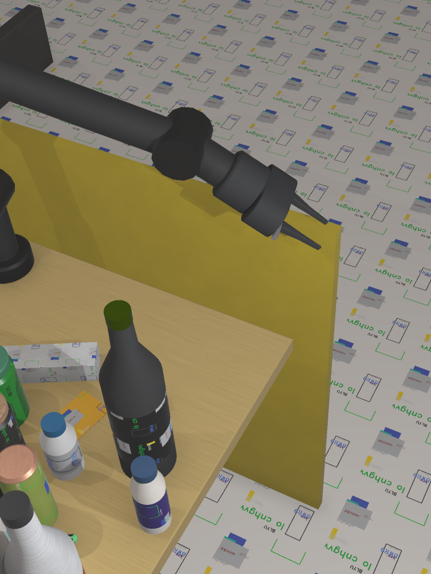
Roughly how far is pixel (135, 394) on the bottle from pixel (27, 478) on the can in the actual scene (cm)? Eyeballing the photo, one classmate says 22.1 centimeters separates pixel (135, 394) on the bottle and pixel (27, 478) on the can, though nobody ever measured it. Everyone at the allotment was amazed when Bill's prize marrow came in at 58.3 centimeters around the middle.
Around 15.9 centimeters.

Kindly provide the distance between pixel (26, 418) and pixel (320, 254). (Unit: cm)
It's about 49.5 centimeters.

